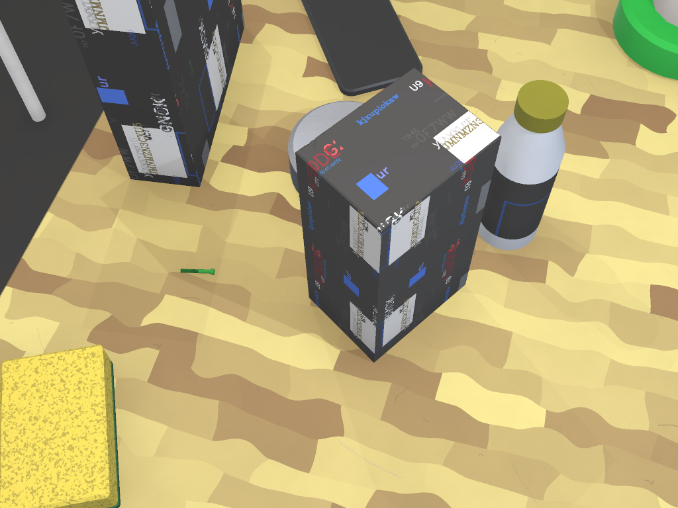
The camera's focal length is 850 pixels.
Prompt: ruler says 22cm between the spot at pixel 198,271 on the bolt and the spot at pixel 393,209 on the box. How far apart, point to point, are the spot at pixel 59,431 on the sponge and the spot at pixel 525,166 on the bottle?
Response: 33.2cm.

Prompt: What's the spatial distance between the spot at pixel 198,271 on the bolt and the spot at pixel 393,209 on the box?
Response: 22cm.

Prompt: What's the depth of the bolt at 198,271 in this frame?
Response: 60.8cm.

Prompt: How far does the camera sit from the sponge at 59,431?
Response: 52.2cm.

